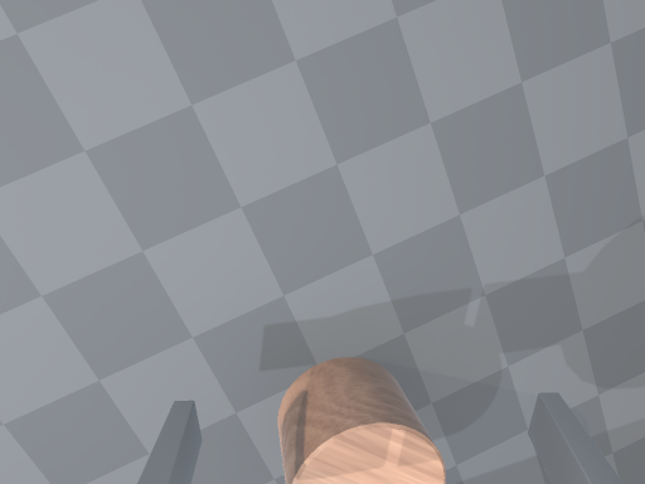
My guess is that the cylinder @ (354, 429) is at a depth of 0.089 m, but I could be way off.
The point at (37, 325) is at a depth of 0.121 m.
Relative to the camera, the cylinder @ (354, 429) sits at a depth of 0.108 m.
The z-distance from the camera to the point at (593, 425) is 0.165 m.
